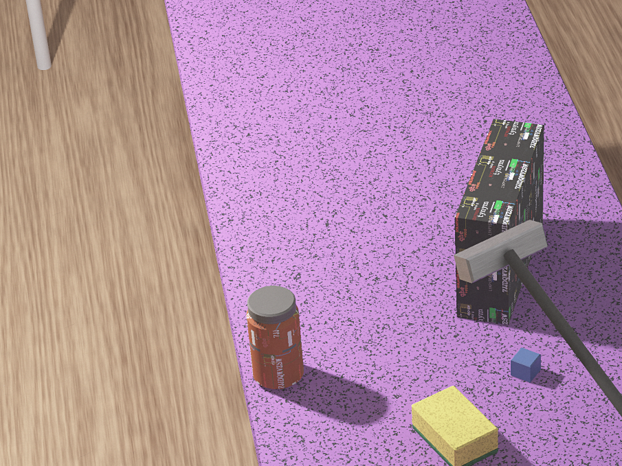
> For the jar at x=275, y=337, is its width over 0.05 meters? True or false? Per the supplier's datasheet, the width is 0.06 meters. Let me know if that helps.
true
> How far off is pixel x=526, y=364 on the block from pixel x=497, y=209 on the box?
0.19 meters
